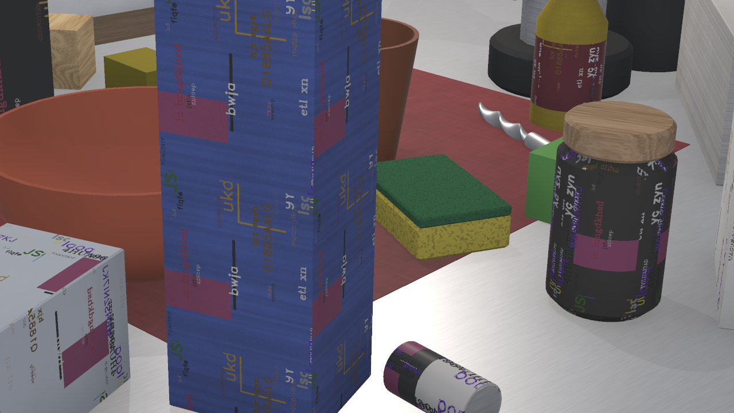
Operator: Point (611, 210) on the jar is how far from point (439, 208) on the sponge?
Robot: They're about 0.124 meters apart.
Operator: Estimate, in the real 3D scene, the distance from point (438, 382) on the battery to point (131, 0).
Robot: They're about 3.981 meters apart.
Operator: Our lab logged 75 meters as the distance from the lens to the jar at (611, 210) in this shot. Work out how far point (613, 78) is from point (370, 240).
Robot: Around 0.48 meters.
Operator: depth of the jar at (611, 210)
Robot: 75 meters can't be right. It looks like about 0.661 meters.
